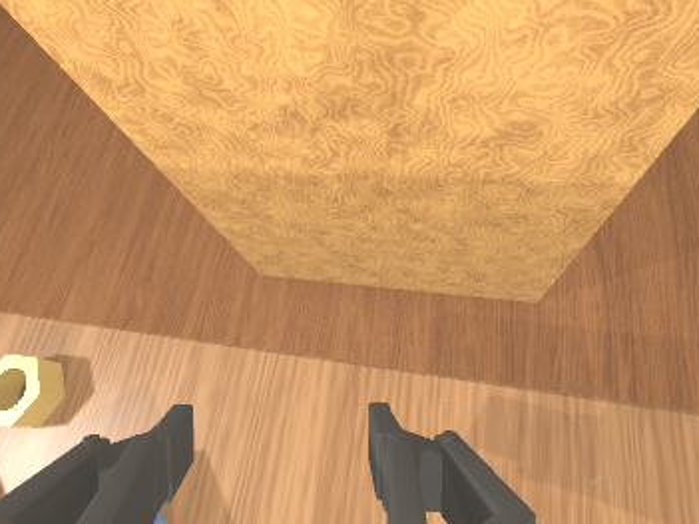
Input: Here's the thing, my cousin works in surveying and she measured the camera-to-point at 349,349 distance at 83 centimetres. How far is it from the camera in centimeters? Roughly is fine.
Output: 83 centimetres
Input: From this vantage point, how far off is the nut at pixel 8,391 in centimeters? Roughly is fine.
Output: 23 centimetres
